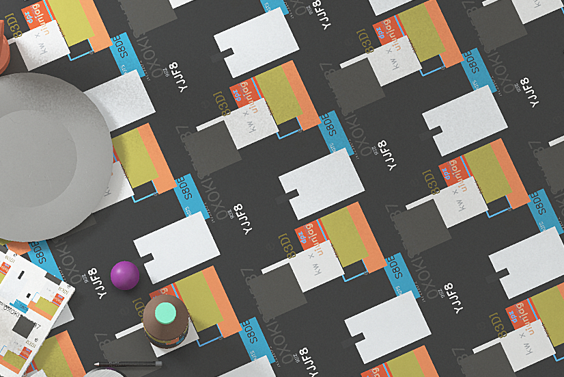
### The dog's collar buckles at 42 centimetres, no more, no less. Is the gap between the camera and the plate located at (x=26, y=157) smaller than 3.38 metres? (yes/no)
no

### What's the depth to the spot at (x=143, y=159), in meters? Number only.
4.98

